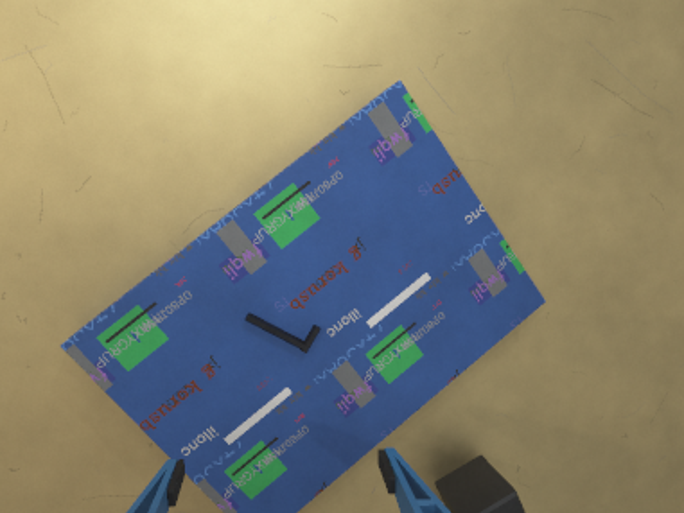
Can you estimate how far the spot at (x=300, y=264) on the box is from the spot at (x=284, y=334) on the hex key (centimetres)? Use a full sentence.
The distance from the spot at (x=284, y=334) on the hex key to the spot at (x=300, y=264) on the box is 3.6 centimeters.

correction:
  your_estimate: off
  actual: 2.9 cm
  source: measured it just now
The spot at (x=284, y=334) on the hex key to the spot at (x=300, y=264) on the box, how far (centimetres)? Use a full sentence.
The distance from the spot at (x=284, y=334) on the hex key to the spot at (x=300, y=264) on the box is 2.9 centimeters.

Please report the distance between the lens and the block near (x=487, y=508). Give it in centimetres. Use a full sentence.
The camera depth at the block near (x=487, y=508) is 19.3 centimeters.

